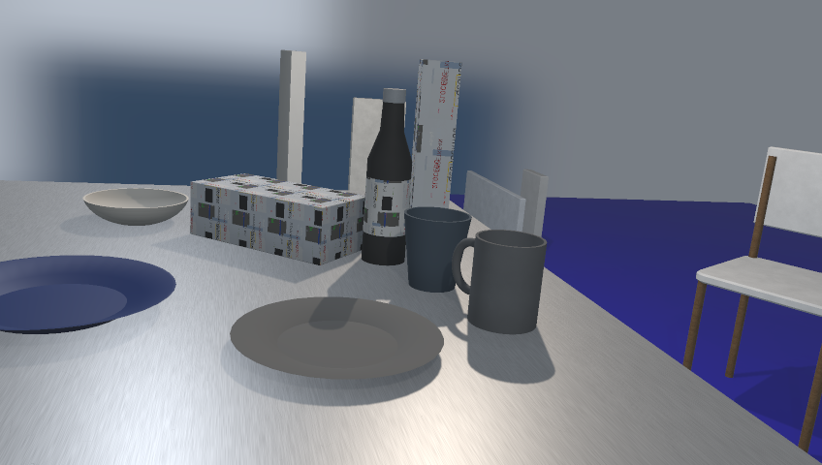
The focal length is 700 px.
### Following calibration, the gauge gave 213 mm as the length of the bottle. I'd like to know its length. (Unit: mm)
213 mm

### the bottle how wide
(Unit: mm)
52 mm

